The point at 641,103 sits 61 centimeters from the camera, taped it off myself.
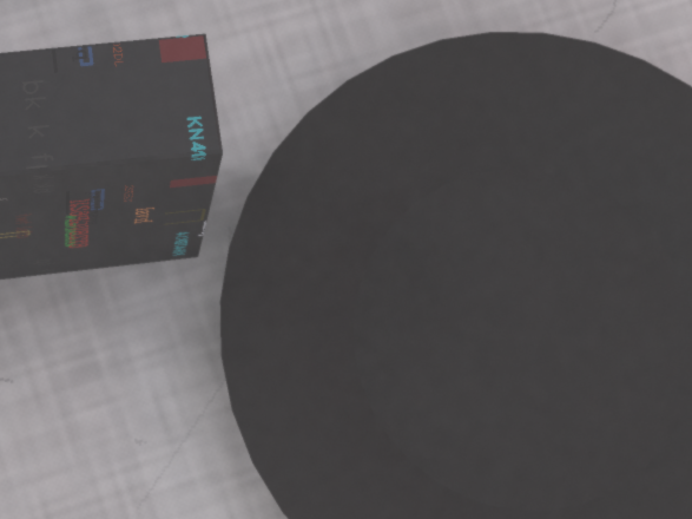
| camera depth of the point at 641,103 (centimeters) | 61 |
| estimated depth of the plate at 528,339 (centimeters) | 59.7 |
